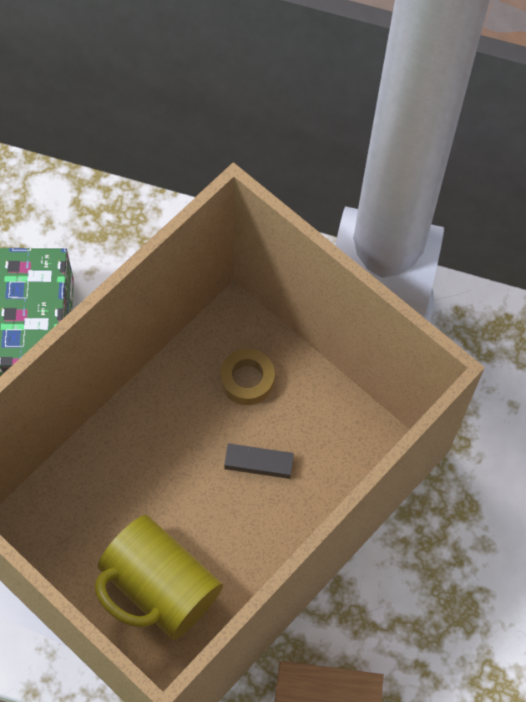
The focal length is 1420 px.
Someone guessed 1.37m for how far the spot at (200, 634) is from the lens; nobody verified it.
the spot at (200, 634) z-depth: 1.35m
